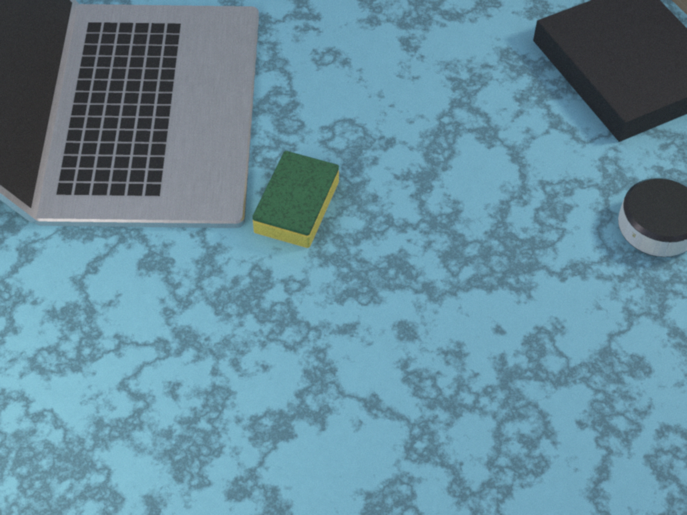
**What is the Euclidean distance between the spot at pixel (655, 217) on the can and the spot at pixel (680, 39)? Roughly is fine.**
About 27 centimeters, straight-line.

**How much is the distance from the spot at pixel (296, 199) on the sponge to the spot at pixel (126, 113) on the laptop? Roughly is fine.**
24 centimeters or so.

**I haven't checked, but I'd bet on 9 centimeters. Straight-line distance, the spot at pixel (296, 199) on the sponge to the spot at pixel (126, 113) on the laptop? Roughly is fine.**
approx 24 centimeters

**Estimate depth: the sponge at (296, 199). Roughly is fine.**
Depth: 125 centimeters.

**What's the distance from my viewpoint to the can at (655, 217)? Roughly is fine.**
124 centimeters.

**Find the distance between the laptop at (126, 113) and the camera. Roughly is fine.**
About 134 centimeters.

